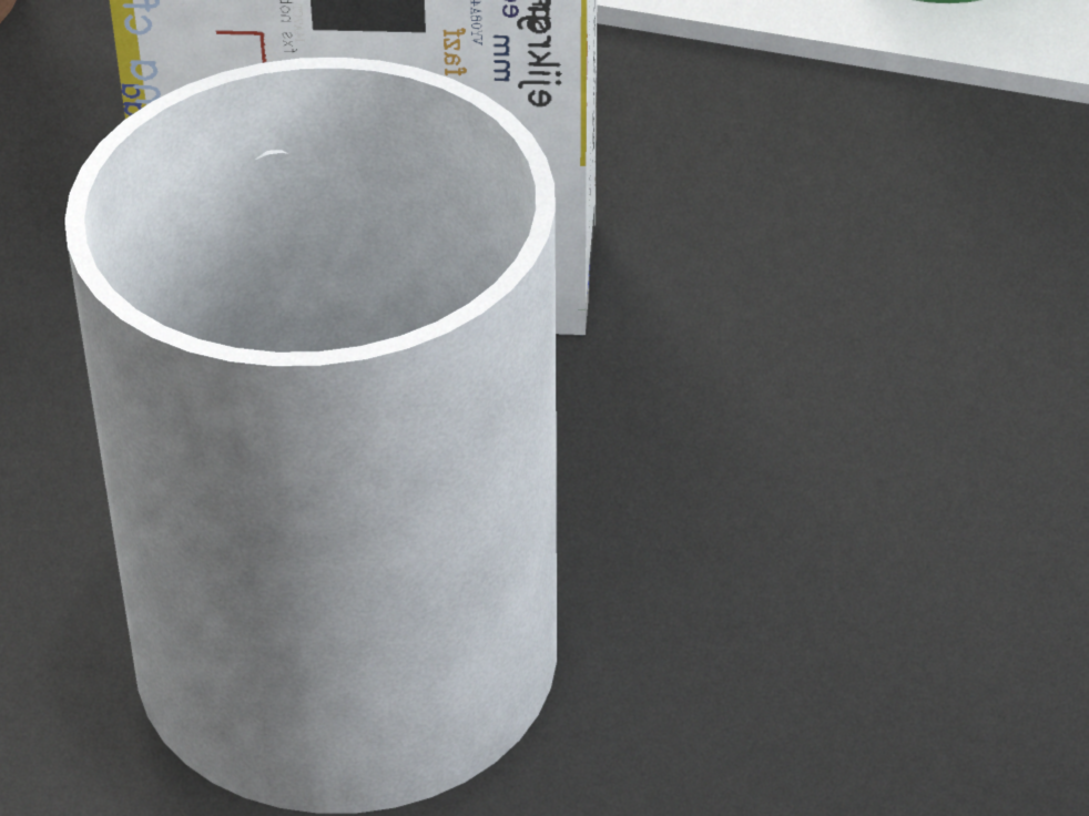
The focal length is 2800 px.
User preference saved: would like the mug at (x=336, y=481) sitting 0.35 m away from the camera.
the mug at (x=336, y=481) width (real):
0.075 m
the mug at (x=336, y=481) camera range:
0.434 m
